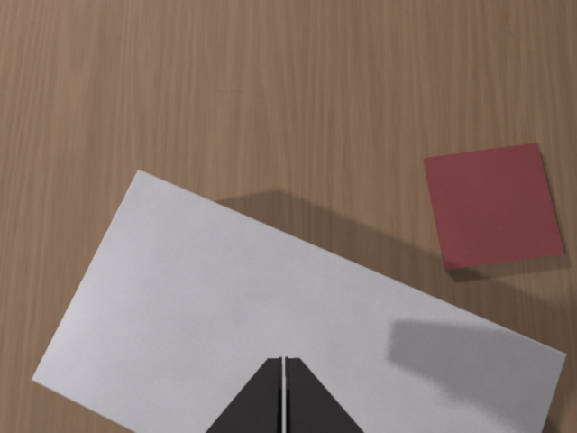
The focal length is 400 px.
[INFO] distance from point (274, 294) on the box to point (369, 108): 0.178 meters
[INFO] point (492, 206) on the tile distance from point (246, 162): 0.179 meters
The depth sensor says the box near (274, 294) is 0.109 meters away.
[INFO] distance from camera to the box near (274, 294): 0.109 meters
